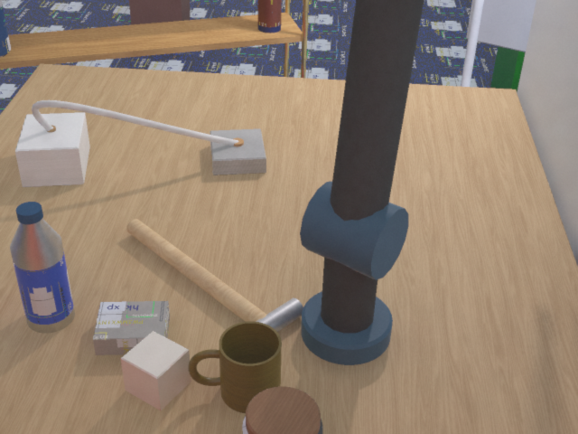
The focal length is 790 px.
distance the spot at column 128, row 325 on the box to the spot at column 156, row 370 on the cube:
11.8 centimetres
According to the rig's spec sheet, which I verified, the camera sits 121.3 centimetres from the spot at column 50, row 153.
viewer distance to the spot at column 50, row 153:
121.3 centimetres
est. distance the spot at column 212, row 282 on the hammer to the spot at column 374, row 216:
27.6 centimetres
